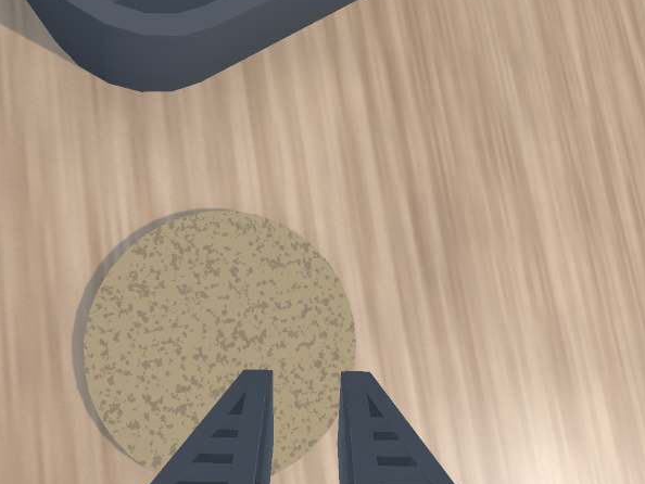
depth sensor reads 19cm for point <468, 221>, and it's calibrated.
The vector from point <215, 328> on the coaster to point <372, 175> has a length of 7cm.
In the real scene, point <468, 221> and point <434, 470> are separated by 14cm, point to point.
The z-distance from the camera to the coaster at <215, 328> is 15cm.
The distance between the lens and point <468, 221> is 19cm.
